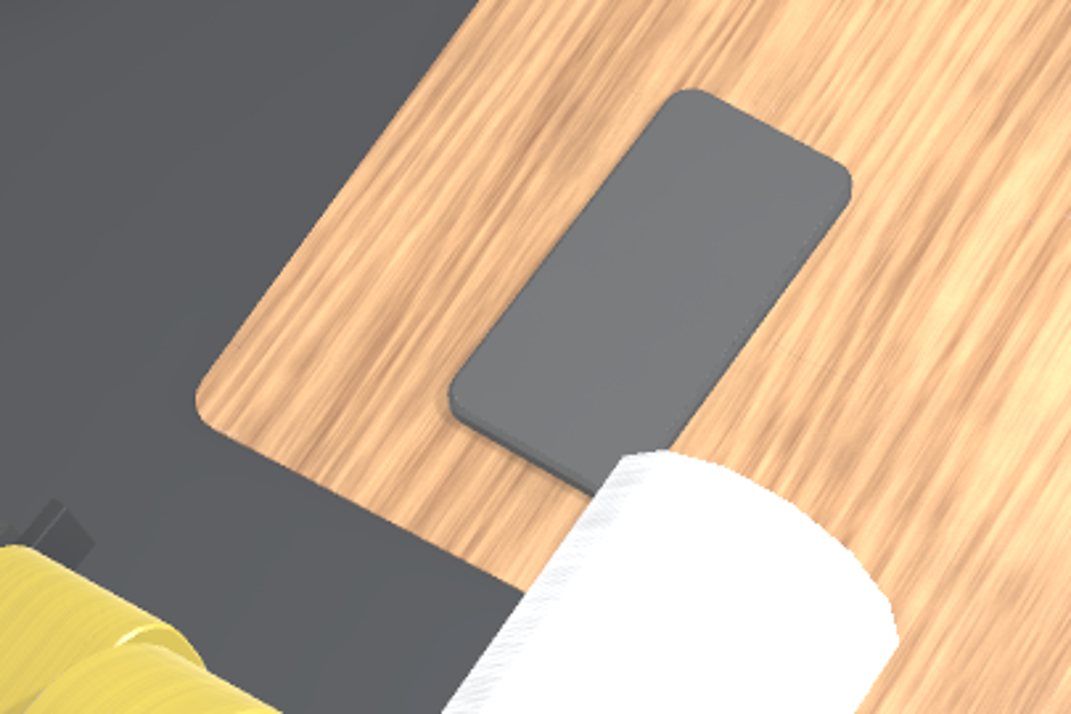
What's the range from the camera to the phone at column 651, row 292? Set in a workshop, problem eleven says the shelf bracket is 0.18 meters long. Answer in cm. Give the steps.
Actual size: about 7.0 cm
Edge pixels: (566, 231), (737, 356)
Size in pixels = sqrt((737 - 566)^2 + (356 - 231)^2) = 212 px
Focal length: about 3820 px
Distance = focal length * actual size / size in pixels = 3820 * 7.0 / 212 = 126.1 cm
